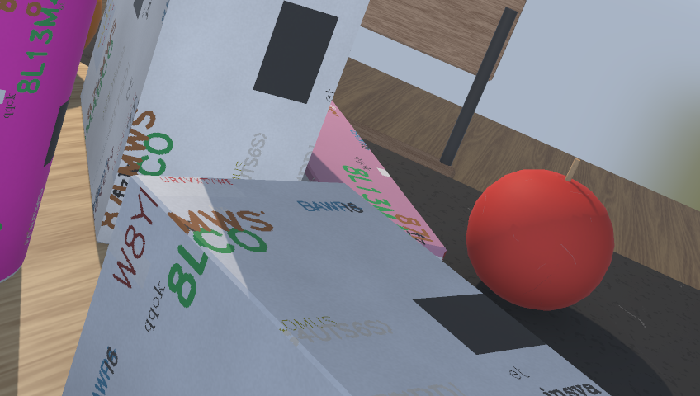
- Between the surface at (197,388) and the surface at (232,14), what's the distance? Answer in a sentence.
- The 3D distance between the surface at (197,388) and the surface at (232,14) comes to 14.9 cm.
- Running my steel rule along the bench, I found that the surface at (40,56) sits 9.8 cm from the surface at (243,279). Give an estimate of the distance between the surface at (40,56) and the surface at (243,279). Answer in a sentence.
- The 3D distance between the surface at (40,56) and the surface at (243,279) comes to 9.8 cm.
